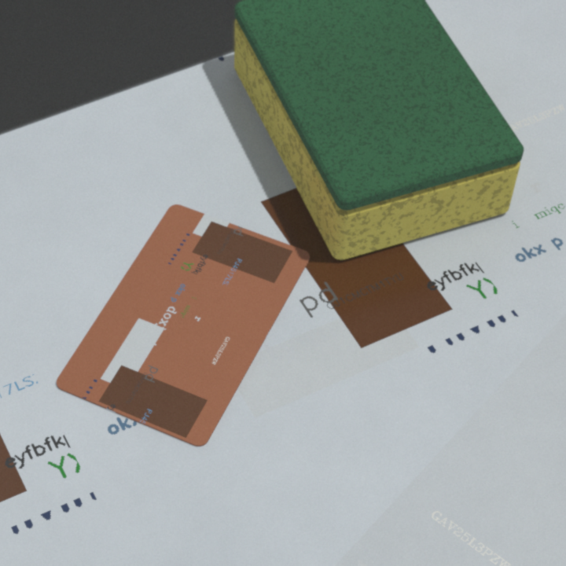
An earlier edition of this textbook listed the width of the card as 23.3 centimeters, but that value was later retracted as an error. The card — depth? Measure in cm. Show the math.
True size ≈ 5.4 cm
Opposite edges: (118, 284), (253, 359)
Size in pixels = √((253 - 118)² + (359 - 284)²) = 154 px
Focal length ≈ 1390 px
Depth = focal length × true size / size in pixels = 1390 × 5.4 / 154 = 48.7 cm
